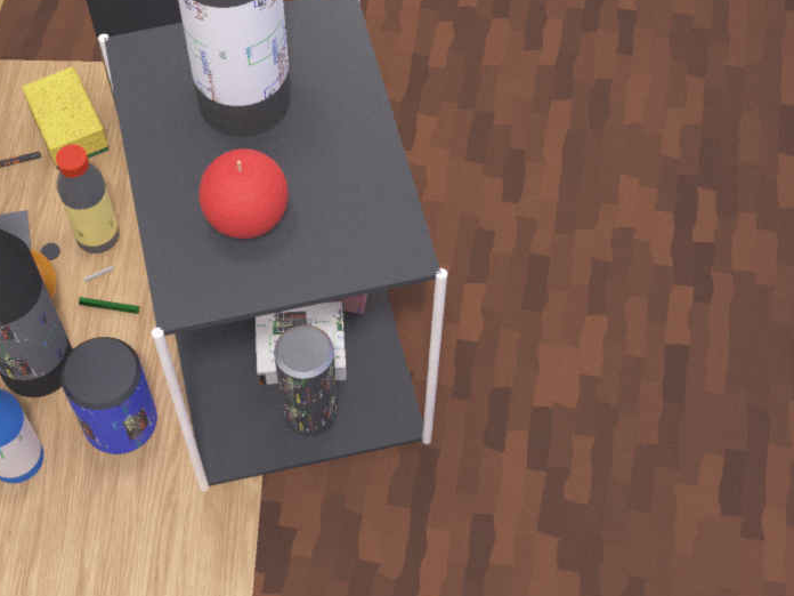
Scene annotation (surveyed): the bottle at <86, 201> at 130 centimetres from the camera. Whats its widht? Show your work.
Depth ≈ 130.0 cm (from the question)
Edge pixels: (62, 206), (106, 191)
Apparent size = √((106 - 62)² + (206 - 191)²) = 46 px
Focal length ≈ 1340 px
Real size = depth · apparent size / focal length = 130.0 · 46 / 1340 = 4.5 cm
